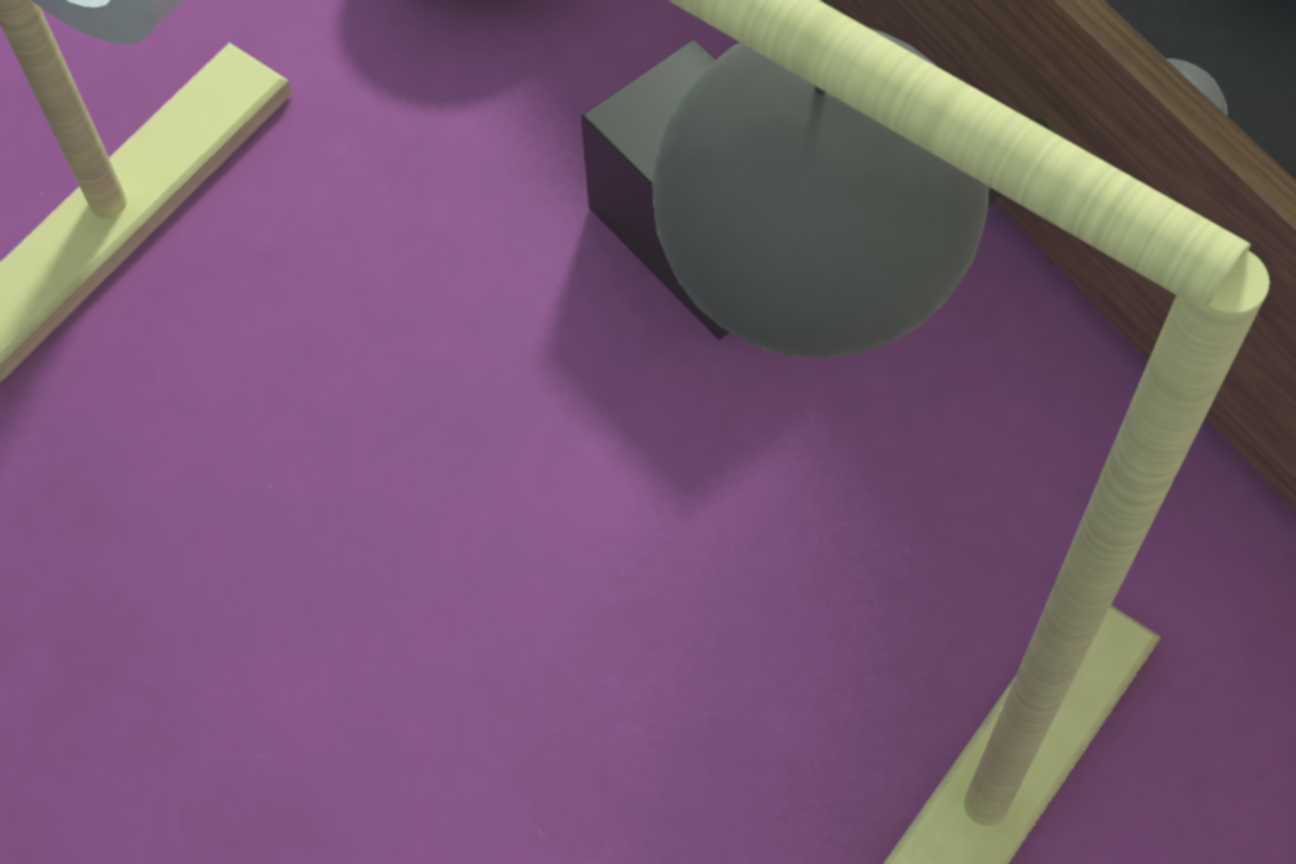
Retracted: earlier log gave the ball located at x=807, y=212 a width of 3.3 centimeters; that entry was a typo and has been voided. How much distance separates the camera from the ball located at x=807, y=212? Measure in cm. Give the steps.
Real span ≈ 6.3 cm
Endpoints: (660, 143), (940, 306)
Span in pixels = √((940 - 660)² + (306 - 143)²) = 324 px
Focal length ≈ 1980 px
Distance from the camera = focal length · real span / span in pixels = 1980 · 6.3 / 324 = 38.5 cm
